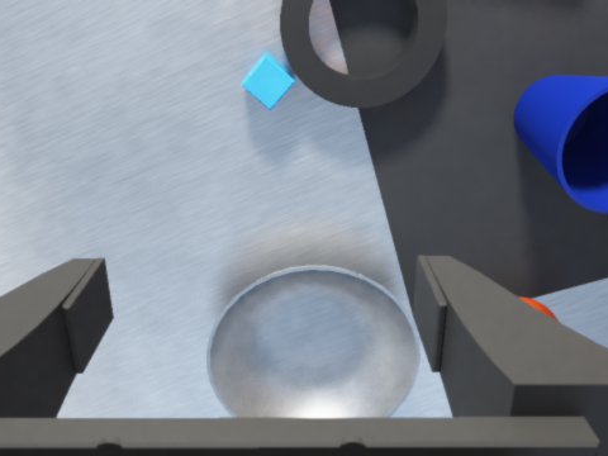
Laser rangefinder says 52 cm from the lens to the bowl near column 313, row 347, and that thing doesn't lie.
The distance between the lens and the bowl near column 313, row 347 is 52 cm.
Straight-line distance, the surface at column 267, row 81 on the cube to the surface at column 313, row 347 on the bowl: 23.9 cm.
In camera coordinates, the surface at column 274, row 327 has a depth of 51.1 cm.
